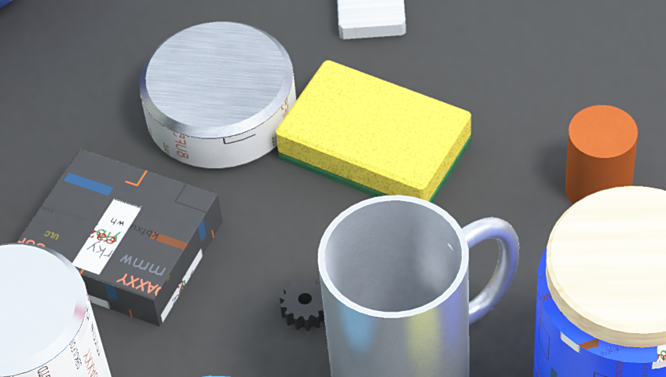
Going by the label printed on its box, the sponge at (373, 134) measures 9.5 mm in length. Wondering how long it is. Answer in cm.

9.5 mm can't be right. It looks like about 9.5 cm.

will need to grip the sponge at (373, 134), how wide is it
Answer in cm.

6.2 cm

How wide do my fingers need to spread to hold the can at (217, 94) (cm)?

8.3 cm

